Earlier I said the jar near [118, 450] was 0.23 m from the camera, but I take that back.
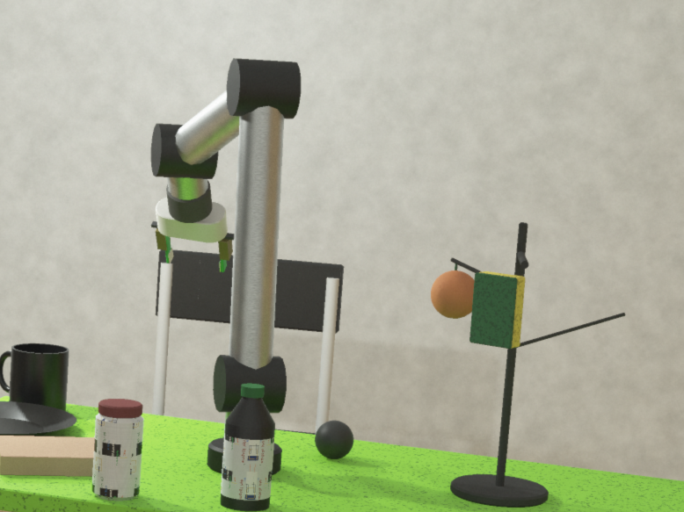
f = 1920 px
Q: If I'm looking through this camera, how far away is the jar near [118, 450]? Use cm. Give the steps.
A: Real span ≈ 6.1 cm
Opposite edges: (94, 448), (142, 451)
Span in the image = √((142 − 94)² + (451 − 448)²) = 48 px
Distance from the camera = focal length × real span / span in the image = 1920 × 6.1 / 48 = 244.0 cm
